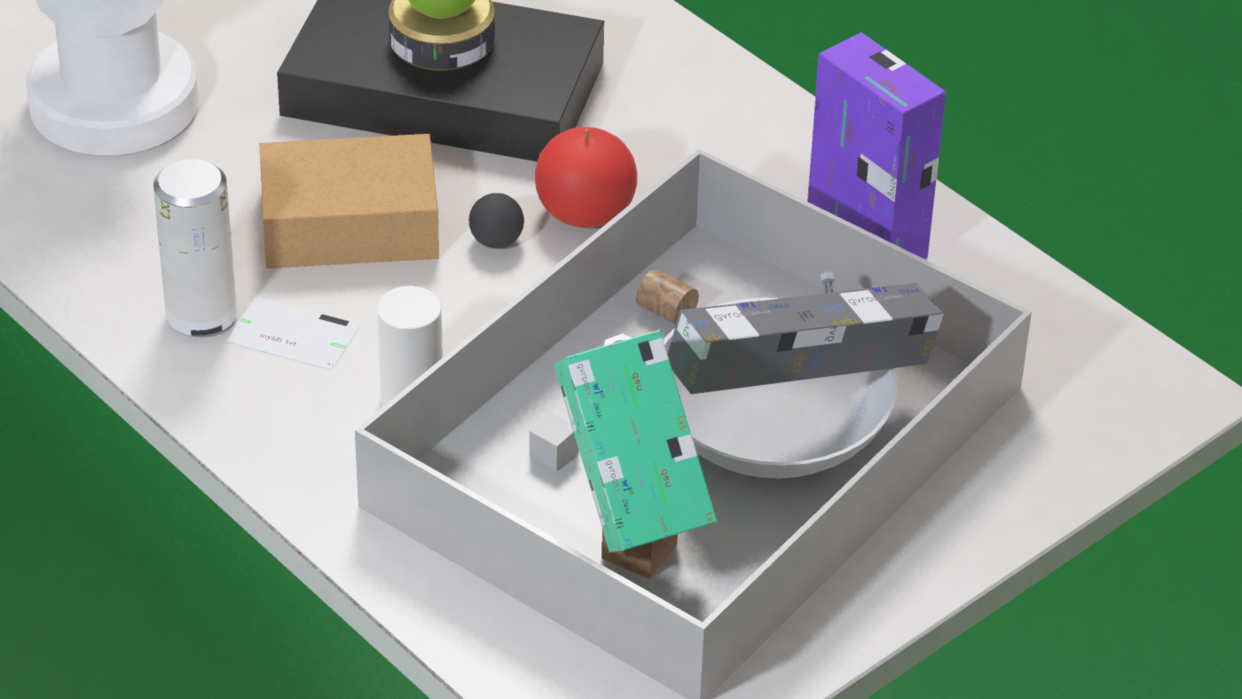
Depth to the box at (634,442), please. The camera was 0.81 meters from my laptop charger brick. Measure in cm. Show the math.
True size ≈ 13.4 cm
Opposite edges: (606, 345), (663, 538)
Size in the image = √((663 − 606)² + (538 − 345)²) = 201 px
Focal length ≈ 3260 px
Distance = focal length × true size ÷ size in the image = 3260 × 13.4 ÷ 201 = 217.3 cm
